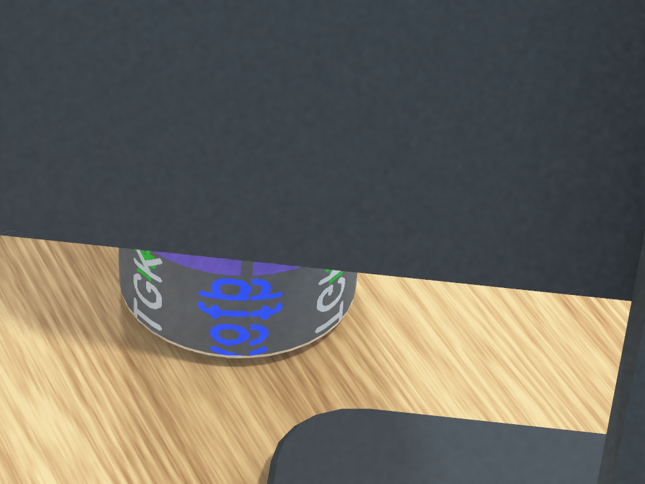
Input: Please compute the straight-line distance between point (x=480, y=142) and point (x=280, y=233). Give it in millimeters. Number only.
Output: 51
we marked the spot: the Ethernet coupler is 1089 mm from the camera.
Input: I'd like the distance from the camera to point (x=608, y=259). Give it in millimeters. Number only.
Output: 457
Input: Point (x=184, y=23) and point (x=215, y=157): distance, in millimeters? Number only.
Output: 34
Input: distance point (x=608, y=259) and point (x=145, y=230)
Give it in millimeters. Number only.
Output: 101
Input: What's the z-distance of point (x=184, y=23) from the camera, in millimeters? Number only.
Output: 430
